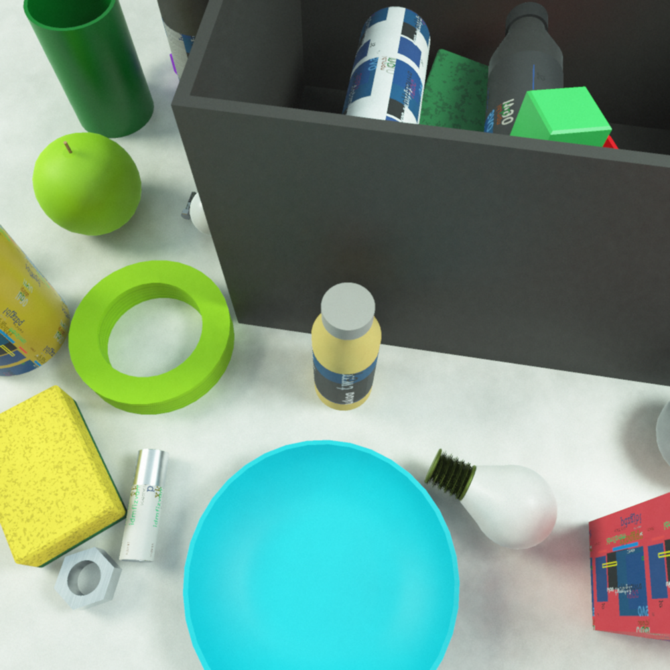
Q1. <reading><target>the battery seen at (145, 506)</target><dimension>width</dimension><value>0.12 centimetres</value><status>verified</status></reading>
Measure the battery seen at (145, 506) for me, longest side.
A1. 7 centimetres

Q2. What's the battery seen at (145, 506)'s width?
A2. About 2 centimetres, going by the photo. Is 0.12 centimetres a typo?

